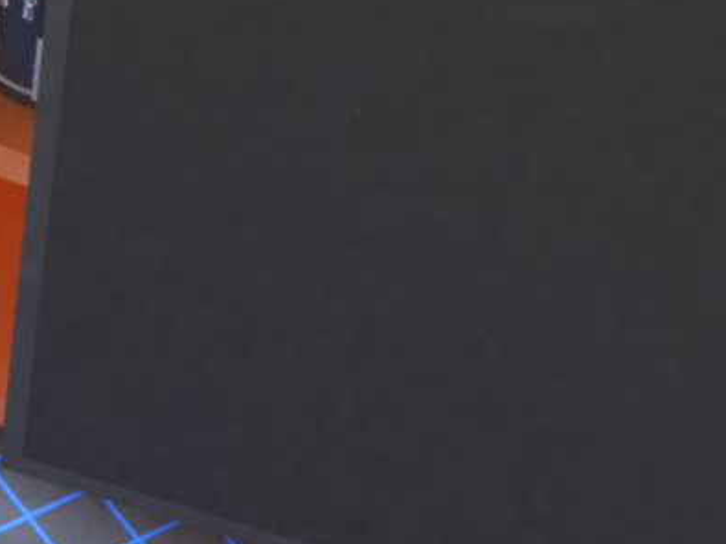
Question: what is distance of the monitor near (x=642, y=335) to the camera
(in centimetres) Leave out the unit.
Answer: 114.7

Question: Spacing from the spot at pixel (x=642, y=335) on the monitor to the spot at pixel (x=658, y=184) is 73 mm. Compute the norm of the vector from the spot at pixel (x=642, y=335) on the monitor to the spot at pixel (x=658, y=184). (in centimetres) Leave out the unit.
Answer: 7.3

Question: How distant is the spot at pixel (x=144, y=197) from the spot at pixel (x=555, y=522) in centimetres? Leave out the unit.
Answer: 20.4

